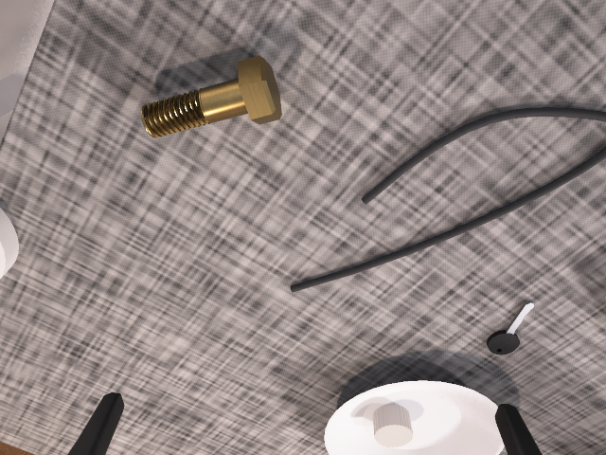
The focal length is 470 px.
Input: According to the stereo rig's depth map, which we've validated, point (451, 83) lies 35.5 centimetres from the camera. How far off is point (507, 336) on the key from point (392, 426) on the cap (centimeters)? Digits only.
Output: 16.7
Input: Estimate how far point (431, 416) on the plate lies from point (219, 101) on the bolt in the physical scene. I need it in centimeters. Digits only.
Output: 45.1
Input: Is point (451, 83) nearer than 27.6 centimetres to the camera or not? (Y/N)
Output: N
